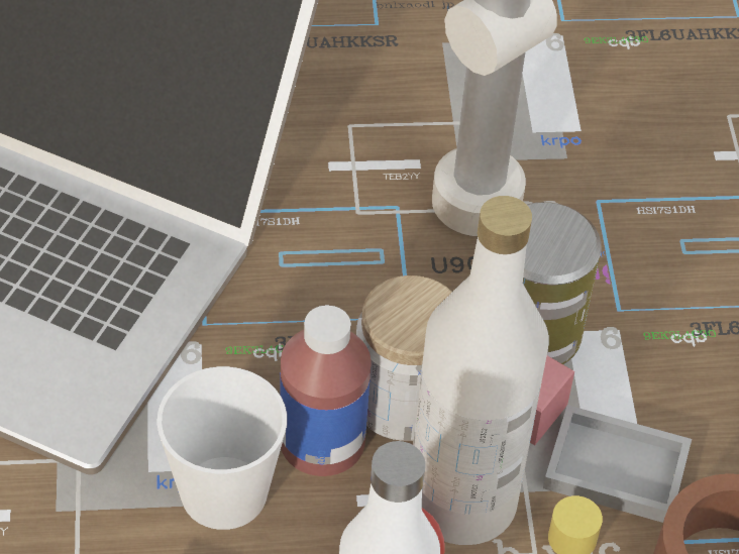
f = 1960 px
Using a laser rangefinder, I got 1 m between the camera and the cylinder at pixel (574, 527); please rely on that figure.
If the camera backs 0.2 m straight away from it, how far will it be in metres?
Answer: 1.2 m
